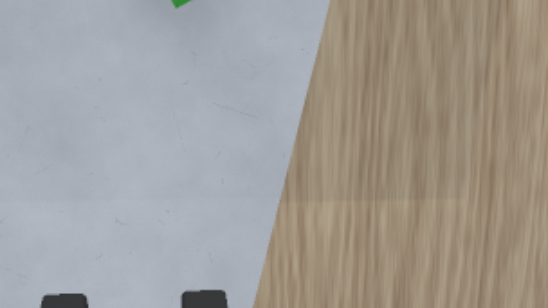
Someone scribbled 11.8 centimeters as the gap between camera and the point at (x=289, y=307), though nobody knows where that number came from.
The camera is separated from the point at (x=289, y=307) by 33.2 centimeters.
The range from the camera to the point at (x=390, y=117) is 33.7 centimeters.
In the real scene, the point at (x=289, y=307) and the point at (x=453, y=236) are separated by 11.1 centimeters, point to point.
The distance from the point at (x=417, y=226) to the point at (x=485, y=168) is 5.4 centimeters.
